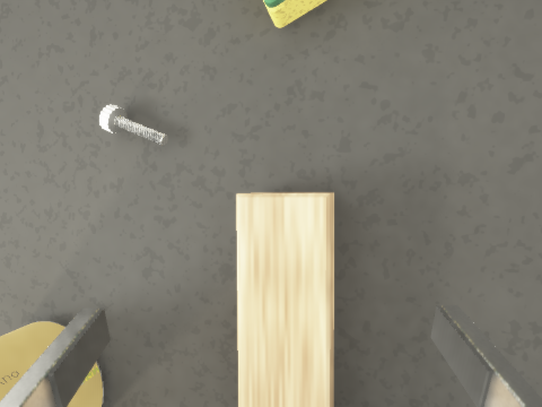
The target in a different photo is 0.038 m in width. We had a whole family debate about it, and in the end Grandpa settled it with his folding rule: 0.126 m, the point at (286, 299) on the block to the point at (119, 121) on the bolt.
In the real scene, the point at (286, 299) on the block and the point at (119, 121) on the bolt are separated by 0.126 m, point to point.
